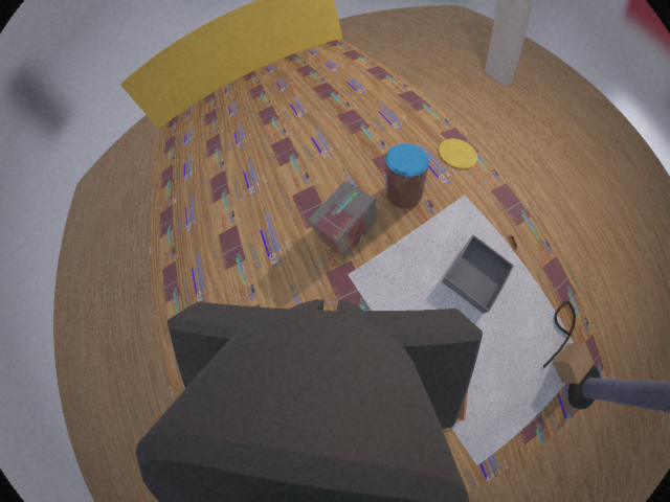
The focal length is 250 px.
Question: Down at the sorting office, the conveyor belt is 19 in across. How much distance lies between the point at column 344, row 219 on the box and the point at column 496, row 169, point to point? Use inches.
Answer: 15 in

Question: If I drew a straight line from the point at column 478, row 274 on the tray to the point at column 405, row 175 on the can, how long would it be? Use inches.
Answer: 8.6 in

